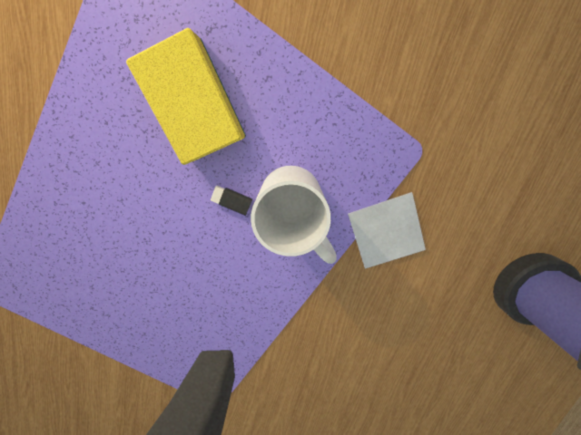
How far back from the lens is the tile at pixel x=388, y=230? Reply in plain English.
In camera coordinates, the tile at pixel x=388, y=230 has a depth of 0.333 m.
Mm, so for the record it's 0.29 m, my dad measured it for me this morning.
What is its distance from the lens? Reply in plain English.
The depth at the tile at pixel x=388, y=230 is 0.29 m.
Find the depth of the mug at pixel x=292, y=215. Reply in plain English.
Along the camera's viewing axis, the mug at pixel x=292, y=215 is 0.284 m out.
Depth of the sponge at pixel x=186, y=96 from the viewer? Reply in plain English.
The z-distance from the camera to the sponge at pixel x=186, y=96 is 0.226 m.
